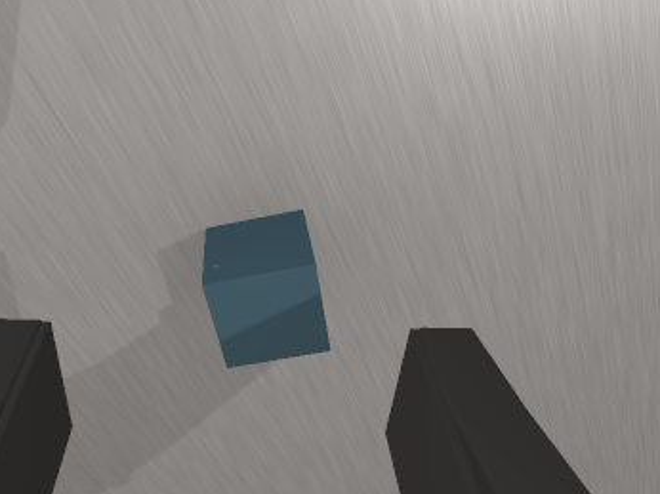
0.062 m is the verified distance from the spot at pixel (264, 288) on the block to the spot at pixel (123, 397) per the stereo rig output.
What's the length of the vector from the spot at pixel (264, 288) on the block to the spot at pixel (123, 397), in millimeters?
62 mm.
